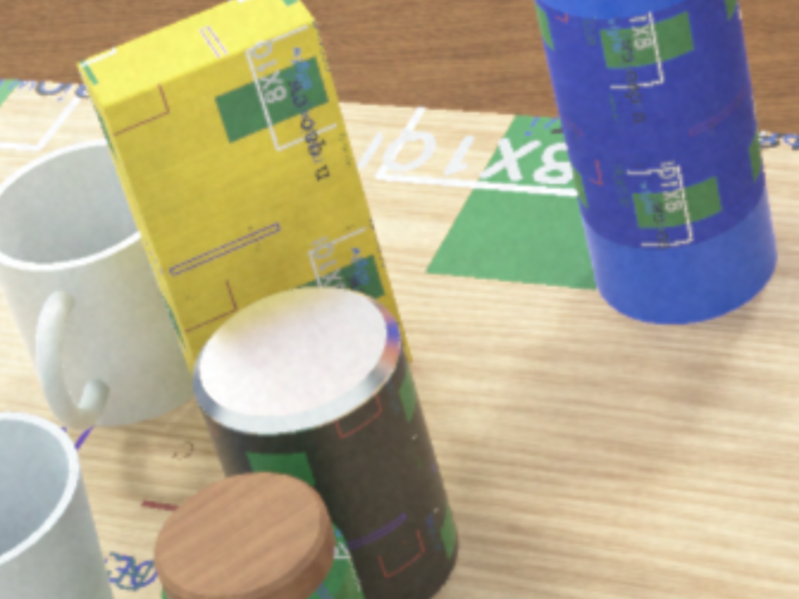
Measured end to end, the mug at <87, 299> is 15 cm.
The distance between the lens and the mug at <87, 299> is 120.7 cm.
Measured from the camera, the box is 114.3 cm away.
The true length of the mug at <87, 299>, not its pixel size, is 15 cm.
